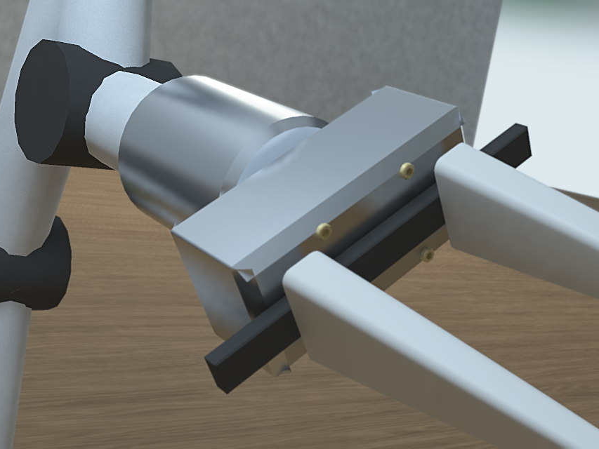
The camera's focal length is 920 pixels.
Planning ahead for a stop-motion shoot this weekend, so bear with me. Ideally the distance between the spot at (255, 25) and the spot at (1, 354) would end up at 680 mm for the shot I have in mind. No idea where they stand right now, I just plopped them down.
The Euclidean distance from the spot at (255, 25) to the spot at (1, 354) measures 4482 mm.
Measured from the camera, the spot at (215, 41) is 4701 mm away.
